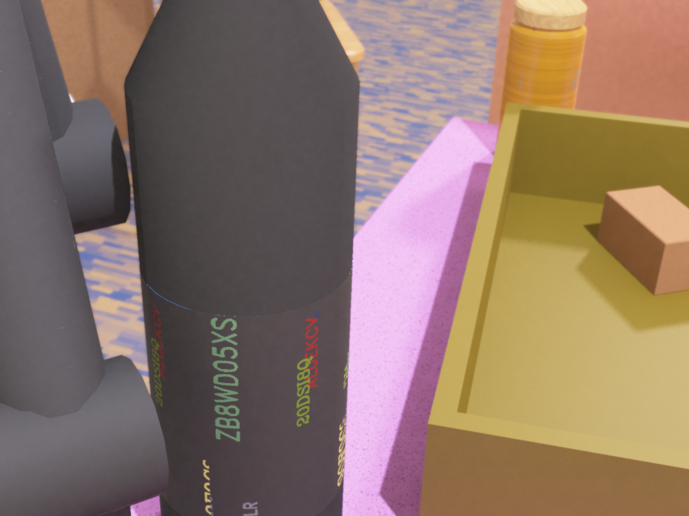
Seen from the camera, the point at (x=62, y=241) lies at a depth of 341 mm.
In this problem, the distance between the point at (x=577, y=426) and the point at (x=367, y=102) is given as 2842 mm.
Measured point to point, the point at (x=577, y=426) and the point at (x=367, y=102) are 2842 mm apart.
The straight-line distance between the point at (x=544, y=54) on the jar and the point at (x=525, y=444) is 467 mm.
